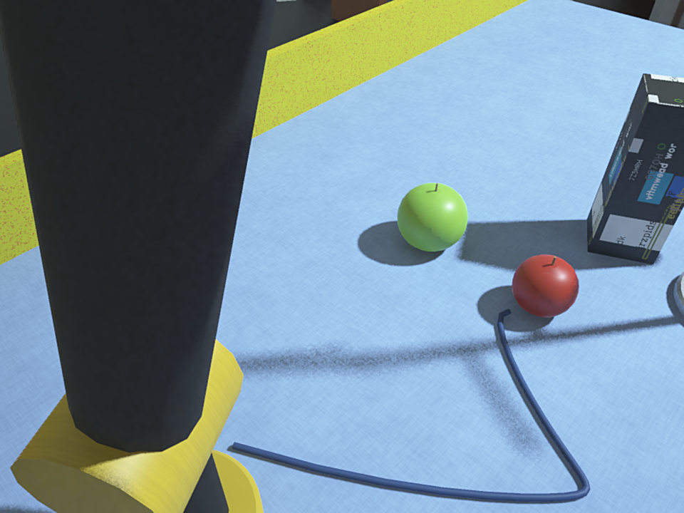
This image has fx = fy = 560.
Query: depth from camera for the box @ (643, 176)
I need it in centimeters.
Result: Roughly 57.9 cm.
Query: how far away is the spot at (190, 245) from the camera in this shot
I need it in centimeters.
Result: Roughly 17.3 cm.
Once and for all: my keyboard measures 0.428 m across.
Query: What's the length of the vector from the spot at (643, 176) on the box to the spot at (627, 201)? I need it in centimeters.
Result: Roughly 3.4 cm.
